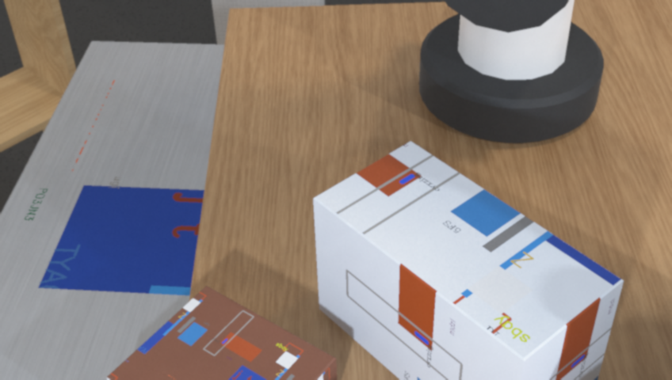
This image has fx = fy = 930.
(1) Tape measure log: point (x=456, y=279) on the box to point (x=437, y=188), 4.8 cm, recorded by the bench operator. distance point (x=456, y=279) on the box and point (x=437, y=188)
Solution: 4.8 cm
